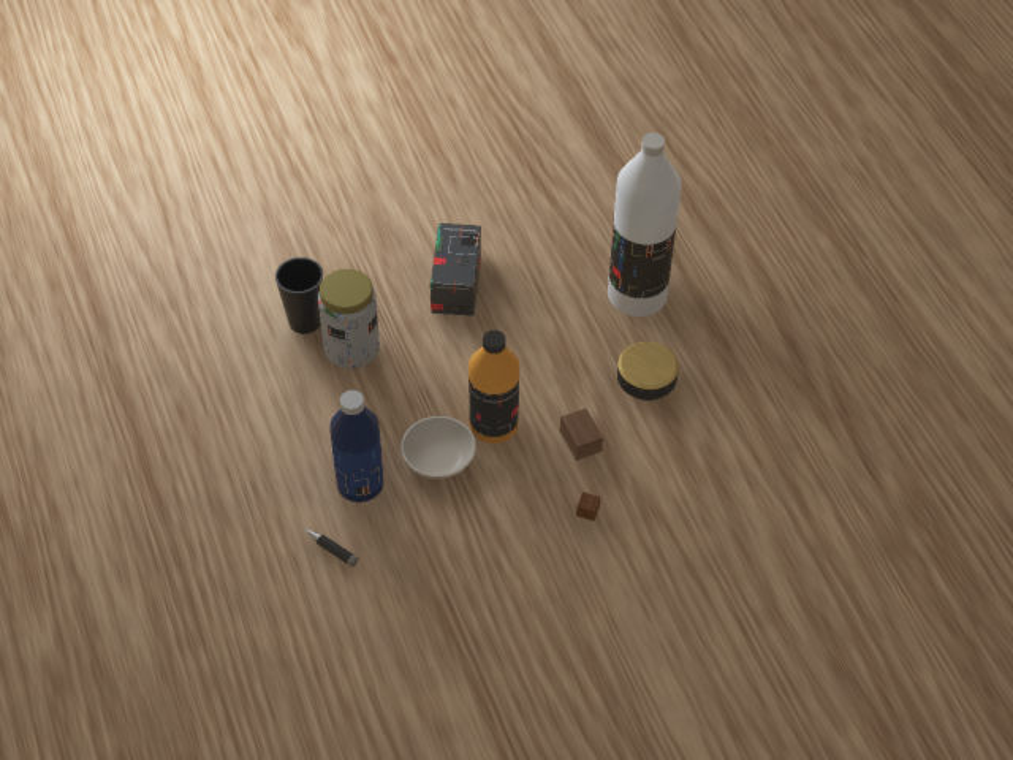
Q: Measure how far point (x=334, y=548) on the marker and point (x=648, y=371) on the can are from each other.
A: About 0.51 meters, straight-line.
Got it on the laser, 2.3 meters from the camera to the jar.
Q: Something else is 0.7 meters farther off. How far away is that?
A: That comes to 3 meters.
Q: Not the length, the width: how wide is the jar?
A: 0.07 meters wide.
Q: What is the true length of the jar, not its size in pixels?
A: 0.14 meters end to end.
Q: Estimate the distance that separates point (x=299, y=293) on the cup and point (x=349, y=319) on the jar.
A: It comes to 0.09 meters.
